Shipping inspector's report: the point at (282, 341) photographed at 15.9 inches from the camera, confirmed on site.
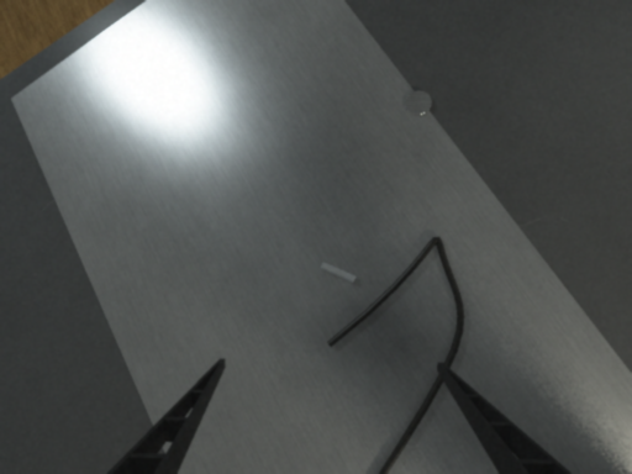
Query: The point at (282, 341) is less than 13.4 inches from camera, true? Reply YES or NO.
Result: NO
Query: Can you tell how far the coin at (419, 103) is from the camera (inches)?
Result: 16.3 inches
